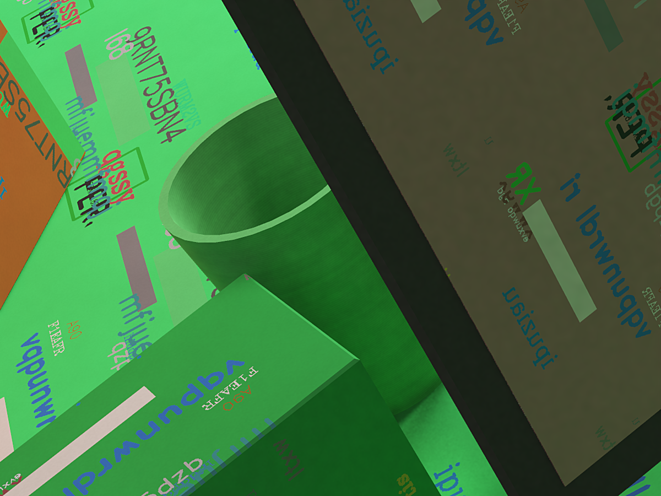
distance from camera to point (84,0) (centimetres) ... 100.3
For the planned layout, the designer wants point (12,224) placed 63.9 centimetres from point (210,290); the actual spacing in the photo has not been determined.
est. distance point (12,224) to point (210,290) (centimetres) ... 9.8
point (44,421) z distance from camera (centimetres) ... 77.7
